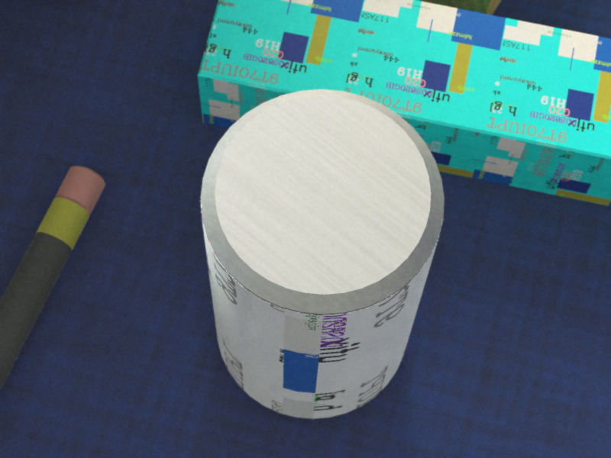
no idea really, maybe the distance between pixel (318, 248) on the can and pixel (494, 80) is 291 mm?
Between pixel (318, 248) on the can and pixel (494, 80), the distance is 141 mm.
